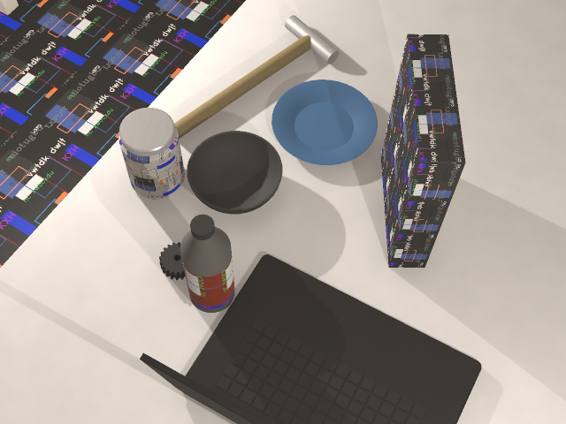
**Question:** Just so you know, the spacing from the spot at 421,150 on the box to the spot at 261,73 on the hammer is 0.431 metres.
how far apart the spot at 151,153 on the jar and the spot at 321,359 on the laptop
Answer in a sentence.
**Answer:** In the real scene, the spot at 151,153 on the jar and the spot at 321,359 on the laptop are separated by 0.347 metres, point to point.

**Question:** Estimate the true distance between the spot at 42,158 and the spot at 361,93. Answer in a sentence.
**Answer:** Taking depth into account, the spot at 42,158 and the spot at 361,93 are 1.123 metres apart.

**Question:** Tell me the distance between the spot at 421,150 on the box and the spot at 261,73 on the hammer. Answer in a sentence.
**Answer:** Between the spot at 421,150 on the box and the spot at 261,73 on the hammer, the distance is 0.431 metres.

